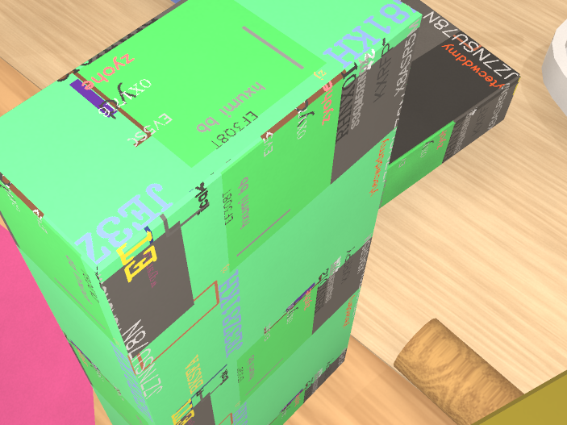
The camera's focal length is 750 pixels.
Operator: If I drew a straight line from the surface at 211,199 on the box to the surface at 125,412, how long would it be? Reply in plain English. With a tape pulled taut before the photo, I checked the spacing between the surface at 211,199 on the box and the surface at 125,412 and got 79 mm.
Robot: It comes to 79 mm.
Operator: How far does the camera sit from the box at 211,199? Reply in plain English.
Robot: 101 mm from the camera.
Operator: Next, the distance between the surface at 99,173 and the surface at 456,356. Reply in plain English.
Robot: Straight line: 145 mm.
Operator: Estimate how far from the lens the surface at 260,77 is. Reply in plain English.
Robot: 108 mm from the camera.
